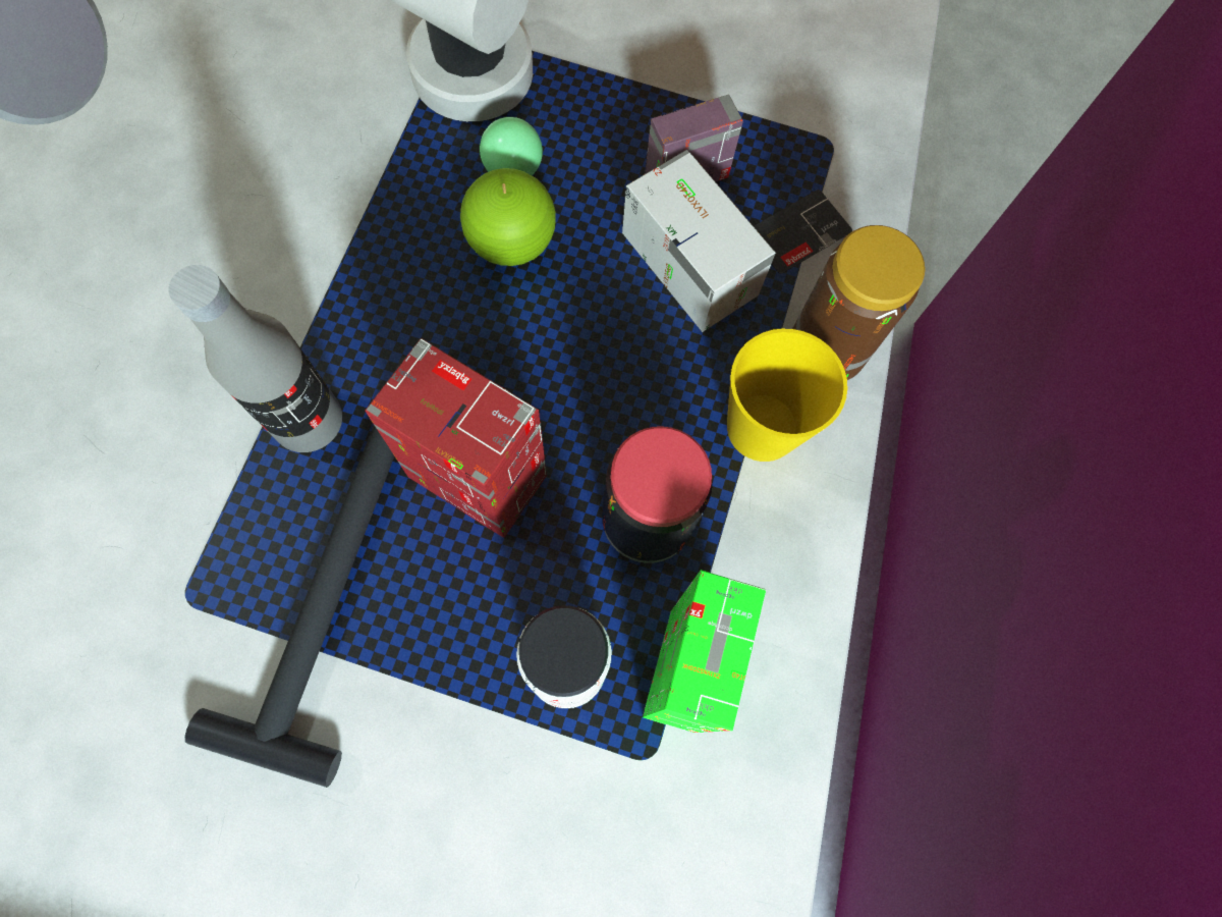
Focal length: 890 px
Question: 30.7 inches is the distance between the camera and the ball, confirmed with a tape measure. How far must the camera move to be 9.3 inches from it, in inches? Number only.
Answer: 21.4

